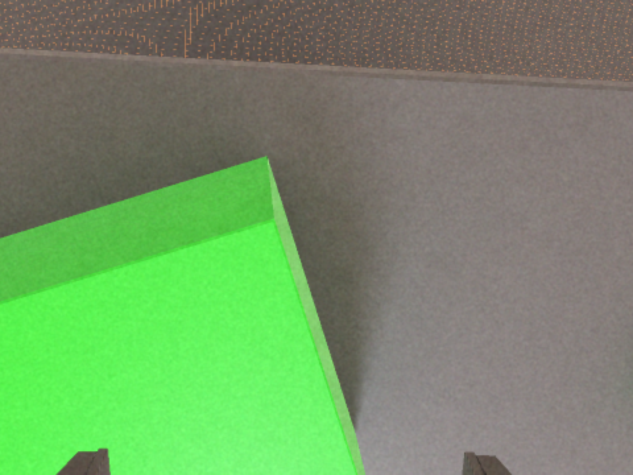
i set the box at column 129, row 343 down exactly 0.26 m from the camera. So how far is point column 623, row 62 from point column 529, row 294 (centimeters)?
about 125.2 cm
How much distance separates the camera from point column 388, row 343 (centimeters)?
about 39.6 cm
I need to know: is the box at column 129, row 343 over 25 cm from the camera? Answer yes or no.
yes
